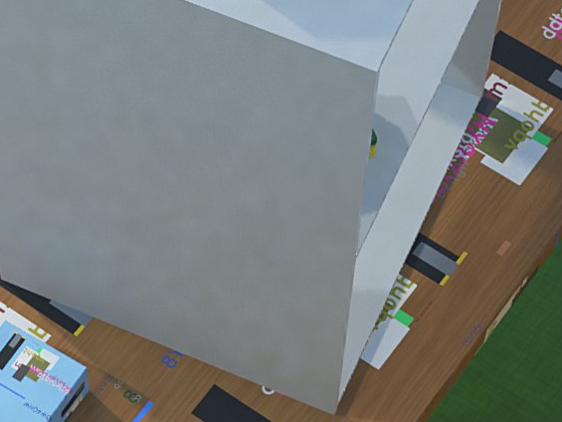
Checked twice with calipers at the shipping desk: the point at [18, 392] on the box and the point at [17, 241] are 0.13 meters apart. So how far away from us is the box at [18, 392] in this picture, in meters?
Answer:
1.88 meters from the camera.
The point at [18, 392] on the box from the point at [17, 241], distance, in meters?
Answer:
From what you told me, 0.13 meters.
